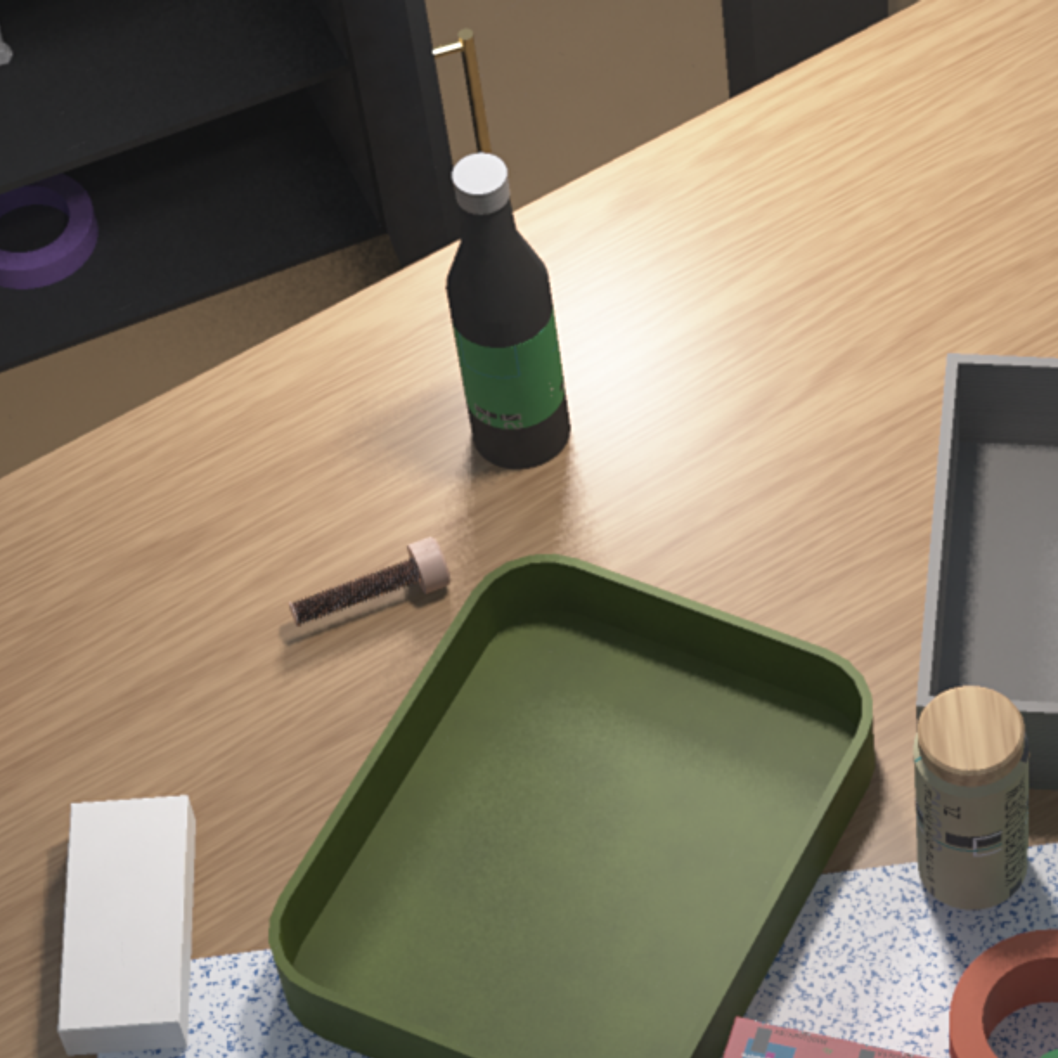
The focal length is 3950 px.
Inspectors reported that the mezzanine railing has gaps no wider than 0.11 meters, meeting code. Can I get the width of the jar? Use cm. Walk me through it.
Depth ≈ 210.8 cm
Endpoints: (915, 798), (1027, 798)
Size in pixels = 1027 − 915 = 112 px
Actual size = depth × size in pixels / focal length = 210.8 × 112 / 3950 = 6.0 cm
